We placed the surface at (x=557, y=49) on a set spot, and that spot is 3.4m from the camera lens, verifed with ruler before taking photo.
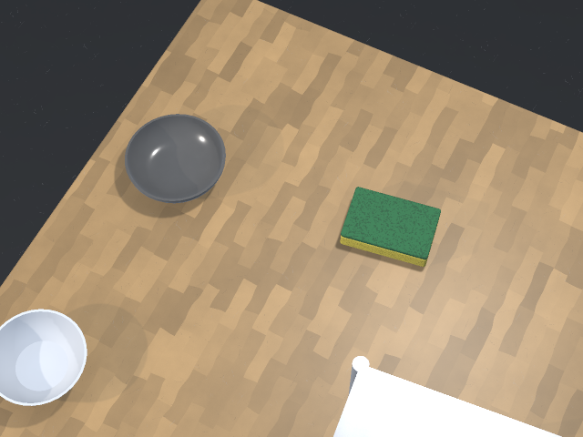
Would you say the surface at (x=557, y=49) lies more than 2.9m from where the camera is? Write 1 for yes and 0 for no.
1
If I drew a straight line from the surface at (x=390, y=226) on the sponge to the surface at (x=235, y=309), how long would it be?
Straight line: 0.29m.
